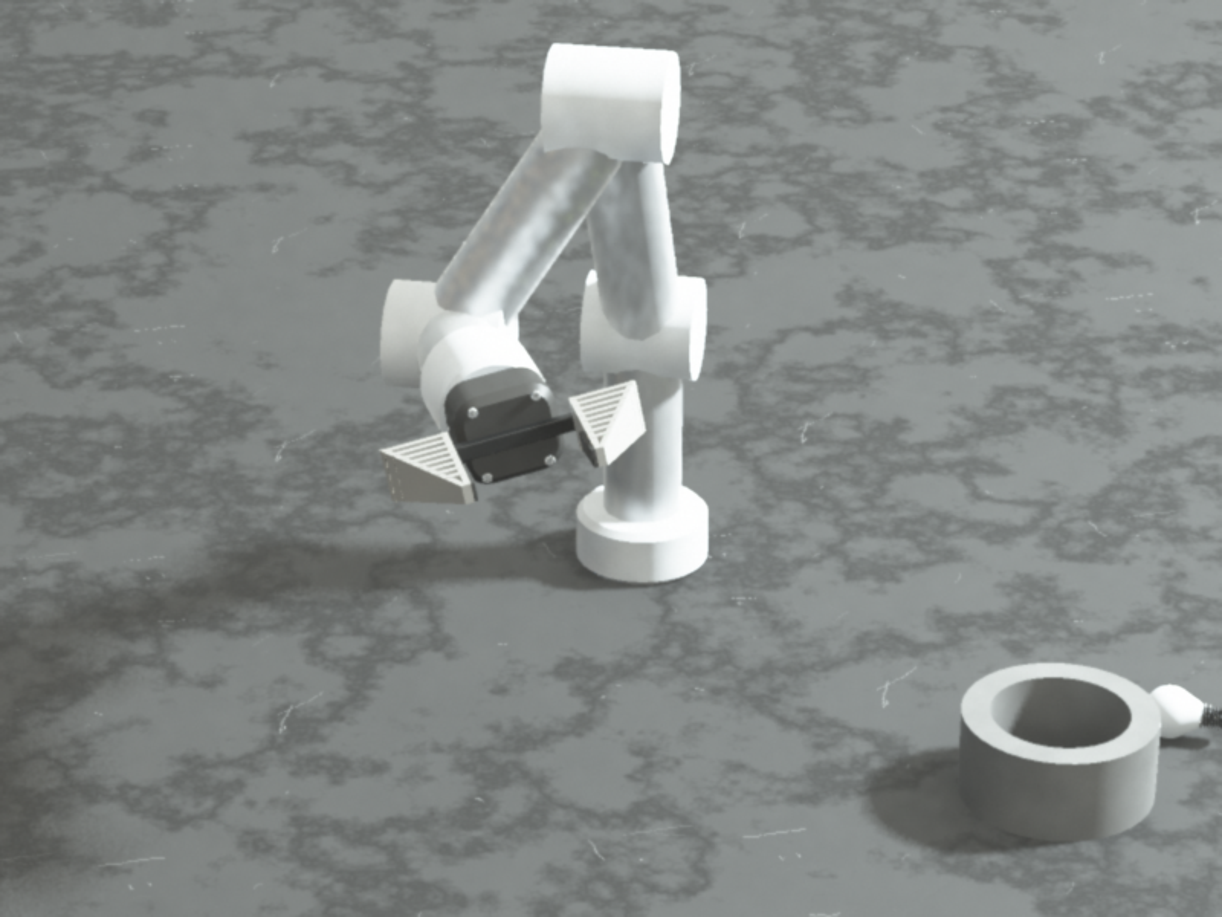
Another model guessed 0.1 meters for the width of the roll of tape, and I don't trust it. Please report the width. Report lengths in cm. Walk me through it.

Distance from the camera ≈ 194.8 cm
Edge pixels: (960, 746), (1157, 758)
Size in pixels = √((1157 − 960)² + (758 − 746)²) = 197 px
Focal length ≈ 3660 px
Actual size = distance from the camera × size in pixels ÷ focal length = 194.8 × 197 ÷ 3660 = 10.5 cm
